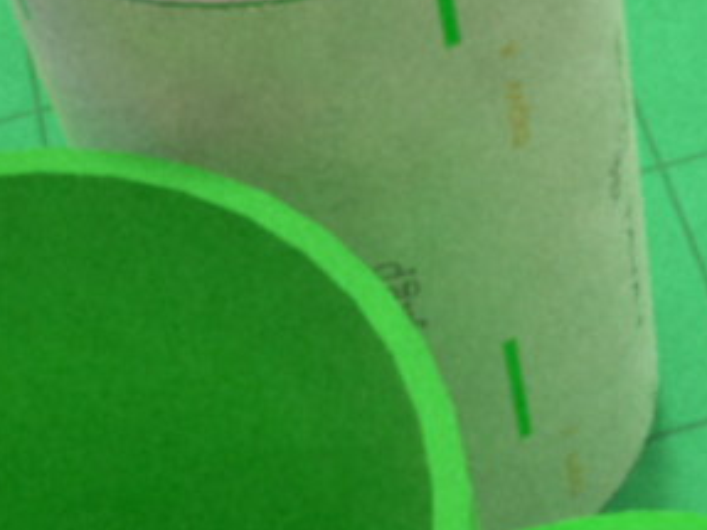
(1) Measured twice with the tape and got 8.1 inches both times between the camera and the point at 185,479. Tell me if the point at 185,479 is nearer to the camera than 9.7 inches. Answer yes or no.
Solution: yes
